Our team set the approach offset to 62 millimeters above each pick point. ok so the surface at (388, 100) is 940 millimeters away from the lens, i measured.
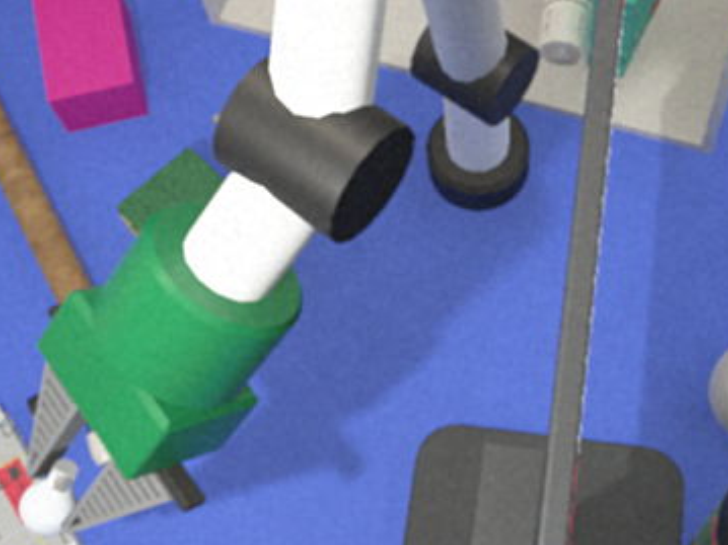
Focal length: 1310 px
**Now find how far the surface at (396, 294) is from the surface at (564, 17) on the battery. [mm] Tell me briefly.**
227 millimeters

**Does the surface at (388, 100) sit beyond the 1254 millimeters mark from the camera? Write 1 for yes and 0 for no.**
0

